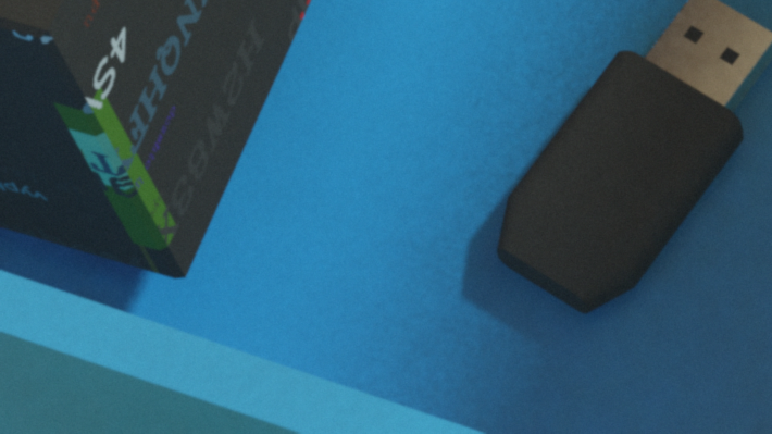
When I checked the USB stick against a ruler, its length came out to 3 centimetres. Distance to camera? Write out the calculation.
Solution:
True size ≈ 3.0 cm (as stated)
Opposite edges: (538, 286), (739, 13)
Apparent size = √((739 − 538)² + (286 − 13)²) = 339 px
Focal length ≈ 4390 px
Depth = focal length × true size / apparent size = 4390 × 3.0 / 339 = 38.8 cm
